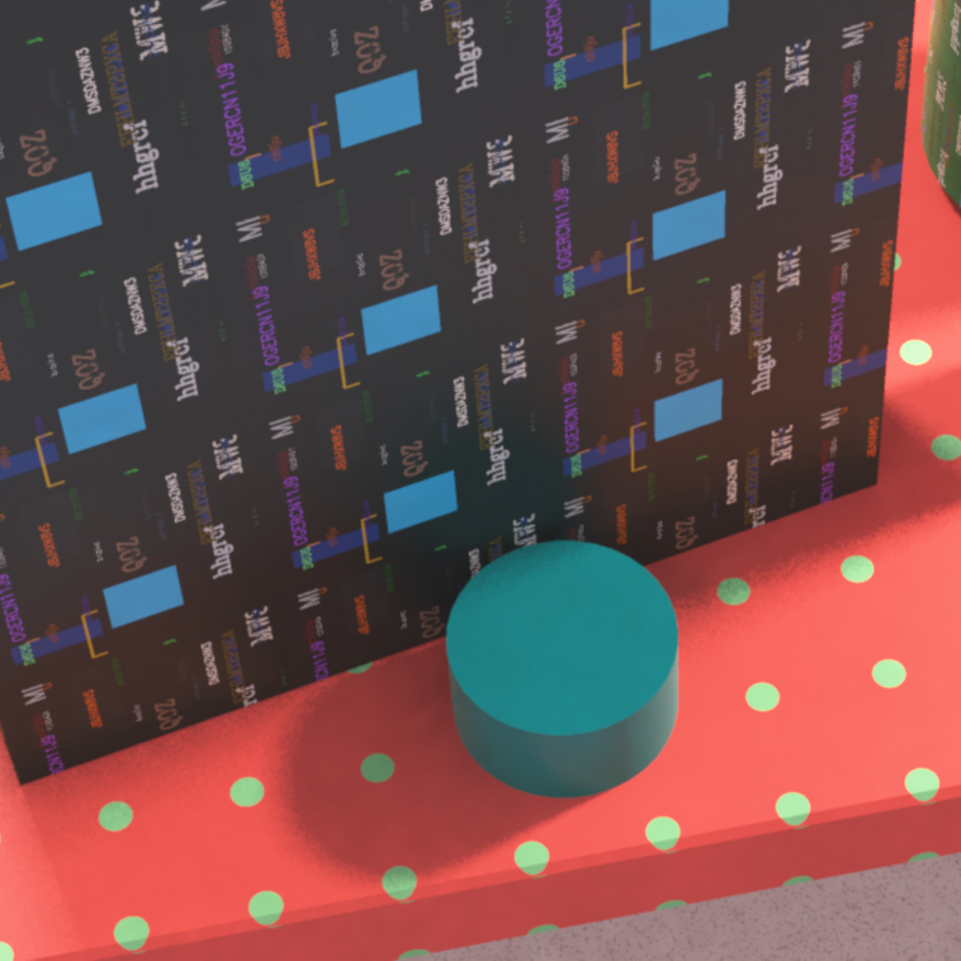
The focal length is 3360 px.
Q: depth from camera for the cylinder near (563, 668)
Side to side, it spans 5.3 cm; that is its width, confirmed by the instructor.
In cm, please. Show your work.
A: Physical size ≈ 5.3 cm, as given
Endpoints: (449, 669), (677, 669)
Size in pixels = 677 - 449 = 228 px
Depth = focal length × physical size / size in pixels = 3360 × 5.3 / 228 = 78.1 cm
